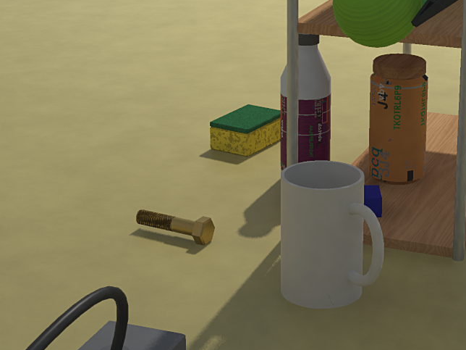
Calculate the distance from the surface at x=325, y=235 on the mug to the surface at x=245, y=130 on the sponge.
41.2 cm.
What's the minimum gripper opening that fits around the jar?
6.2 cm.
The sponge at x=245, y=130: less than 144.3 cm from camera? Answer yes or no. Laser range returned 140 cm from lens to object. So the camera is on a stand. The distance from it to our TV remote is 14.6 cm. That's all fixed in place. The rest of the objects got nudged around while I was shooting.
Yes.
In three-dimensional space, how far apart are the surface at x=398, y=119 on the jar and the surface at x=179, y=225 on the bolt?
25.4 cm.
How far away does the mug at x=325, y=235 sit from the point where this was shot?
103.1 cm.
